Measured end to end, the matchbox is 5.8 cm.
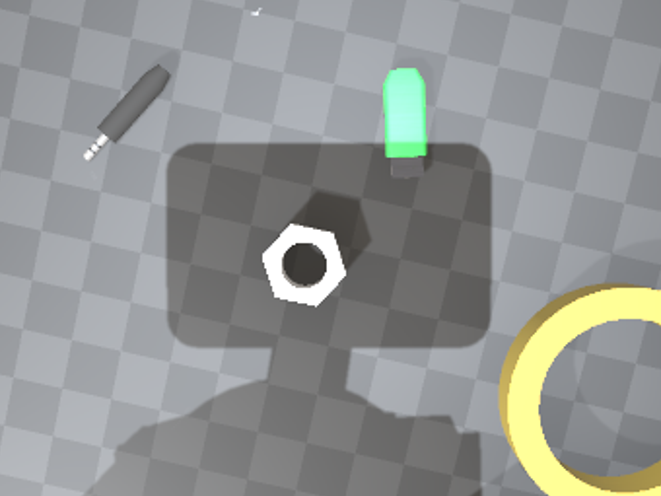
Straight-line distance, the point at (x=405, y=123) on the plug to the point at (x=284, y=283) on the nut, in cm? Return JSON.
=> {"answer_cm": 8.7}
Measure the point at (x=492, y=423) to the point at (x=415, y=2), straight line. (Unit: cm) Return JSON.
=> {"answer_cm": 19}
